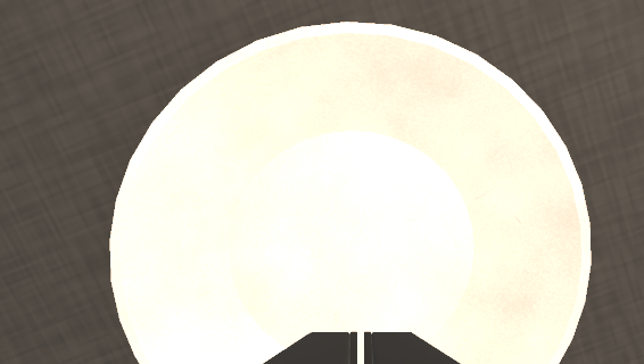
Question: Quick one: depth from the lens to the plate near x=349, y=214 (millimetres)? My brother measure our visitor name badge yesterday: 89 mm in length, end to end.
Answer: About 210 mm

